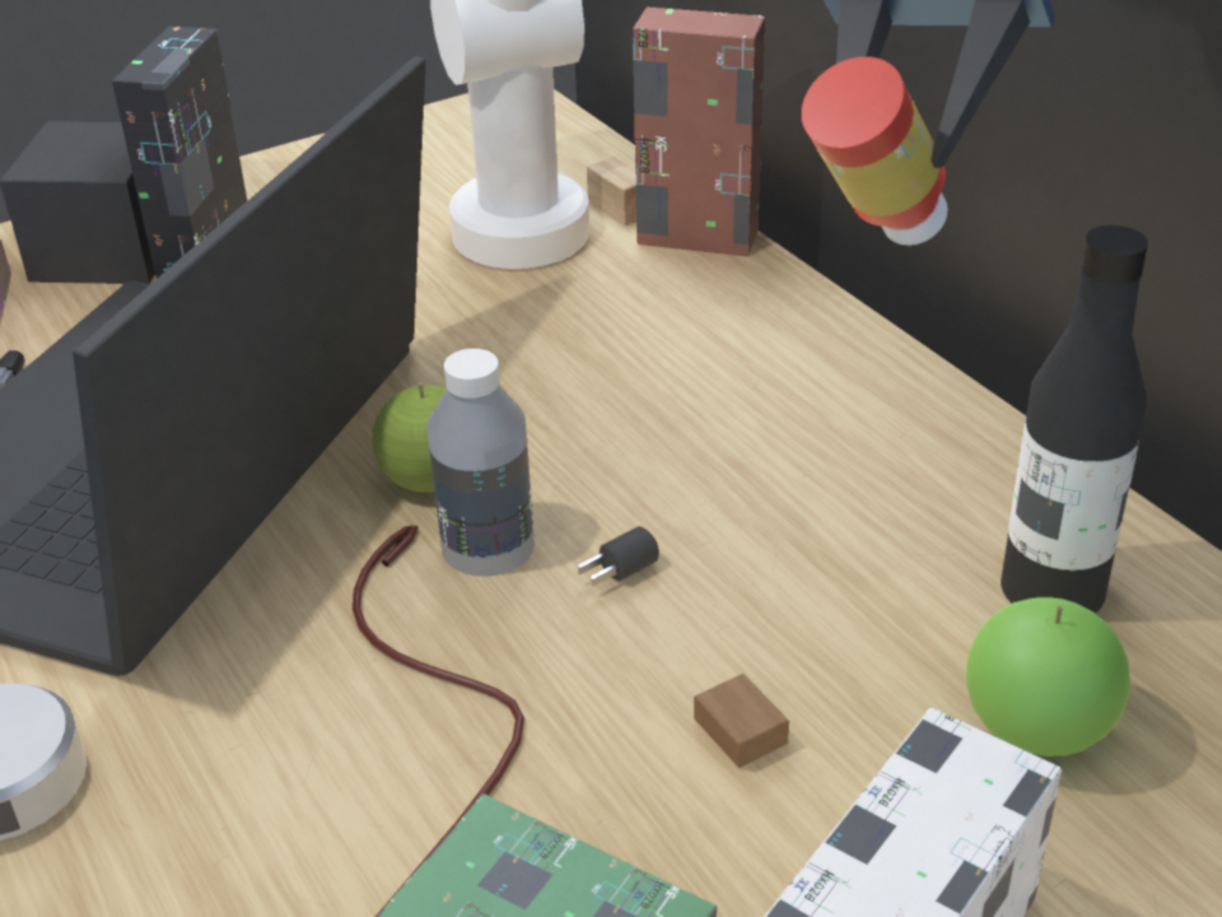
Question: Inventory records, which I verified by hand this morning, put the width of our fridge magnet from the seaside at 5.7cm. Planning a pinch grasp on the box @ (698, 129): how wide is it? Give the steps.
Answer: Depth: about 121.0 cm
Opposite edges: (636, 130), (761, 134)
Apparent size = sqrt((761 - 636)^2 + (134 - 130)^2) = 125 px
Focal length: about 1630 px
Actual size = depth * apparent size / focal length = 121.0 * 125 / 1630 = 9.3 cm
